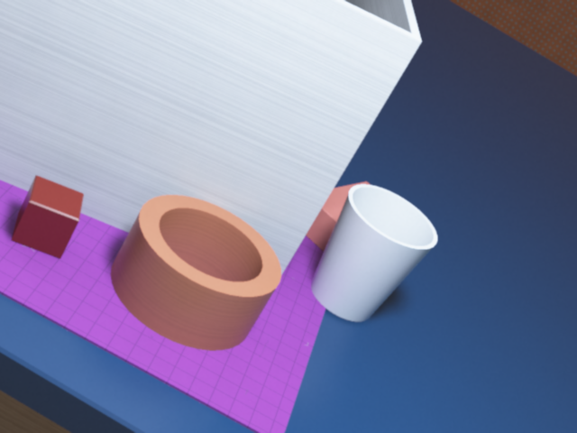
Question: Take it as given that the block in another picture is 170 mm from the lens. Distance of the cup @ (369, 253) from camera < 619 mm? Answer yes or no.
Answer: no

